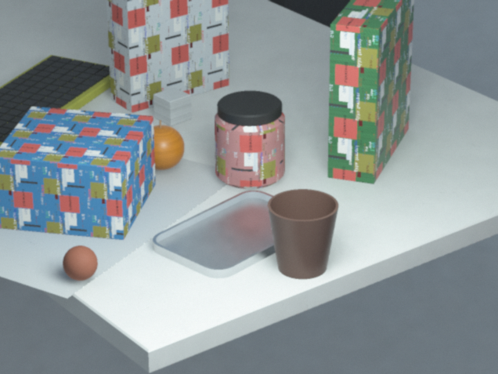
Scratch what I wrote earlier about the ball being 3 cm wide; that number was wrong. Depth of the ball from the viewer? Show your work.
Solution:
Real size ≈ 3.8 cm
Edges: (68, 275), (91, 251)
Apparent size = sqrt((91 - 68)^2 + (275 - 251)^2) = 33 px
Focal length ≈ 1670 px
Depth = focal length * real size / apparent size = 1670 * 3.8 / 33 = 192.3 cm
